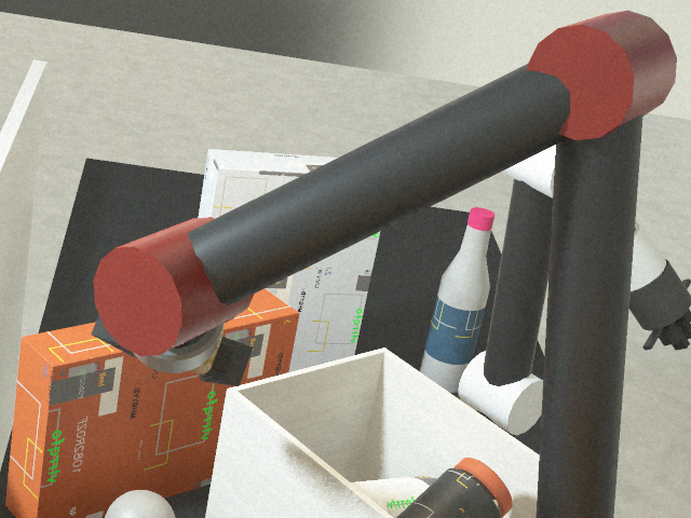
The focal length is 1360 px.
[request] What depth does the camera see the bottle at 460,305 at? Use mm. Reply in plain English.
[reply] 1627 millimetres.
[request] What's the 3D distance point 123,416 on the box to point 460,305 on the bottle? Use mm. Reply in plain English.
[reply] About 496 millimetres, straight-line.
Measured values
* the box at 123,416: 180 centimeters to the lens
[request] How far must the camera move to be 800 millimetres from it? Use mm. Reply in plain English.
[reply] That comes to 1000 millimetres.
